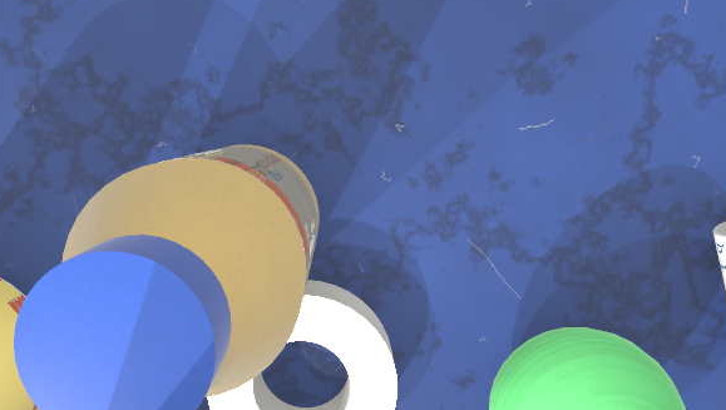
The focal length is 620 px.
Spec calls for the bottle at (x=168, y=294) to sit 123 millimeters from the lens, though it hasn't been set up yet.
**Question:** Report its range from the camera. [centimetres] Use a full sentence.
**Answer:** In camera coordinates, the bottle at (x=168, y=294) has a depth of 8.9 cm.

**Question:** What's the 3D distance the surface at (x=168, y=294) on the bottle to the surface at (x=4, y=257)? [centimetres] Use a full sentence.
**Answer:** Between the surface at (x=168, y=294) on the bottle and the surface at (x=4, y=257), the distance is 15.9 cm.

